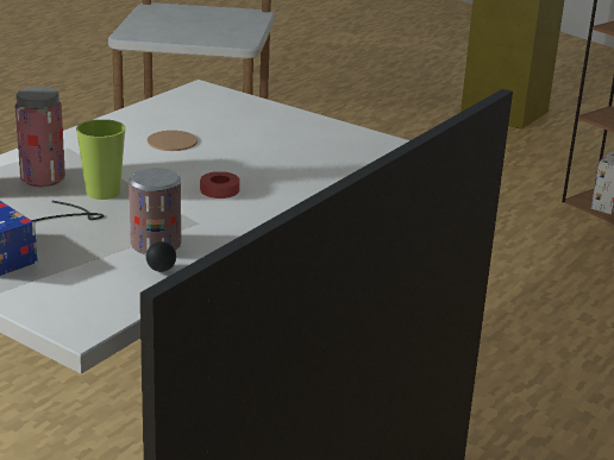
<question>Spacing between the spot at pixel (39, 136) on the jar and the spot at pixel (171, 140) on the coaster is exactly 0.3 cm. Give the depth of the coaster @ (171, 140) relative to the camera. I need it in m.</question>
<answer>About 1.97m.</answer>
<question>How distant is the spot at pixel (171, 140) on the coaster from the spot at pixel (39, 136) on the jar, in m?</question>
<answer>0.3 cm can't be right. It looks like about 0.3m.</answer>
